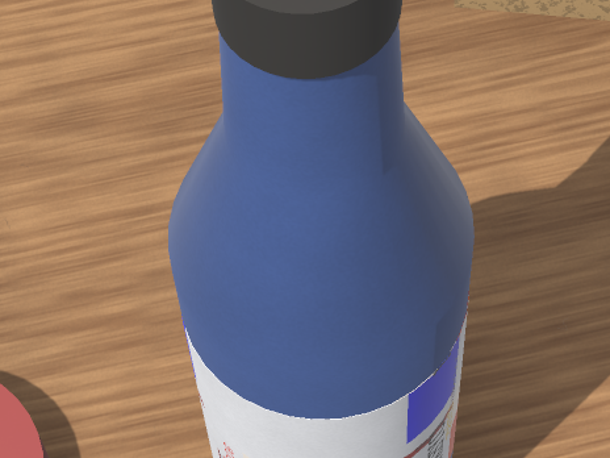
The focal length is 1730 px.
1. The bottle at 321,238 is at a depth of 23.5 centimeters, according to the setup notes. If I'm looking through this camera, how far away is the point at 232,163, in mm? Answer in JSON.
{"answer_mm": 235}
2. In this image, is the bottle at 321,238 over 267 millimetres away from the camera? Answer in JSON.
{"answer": false}
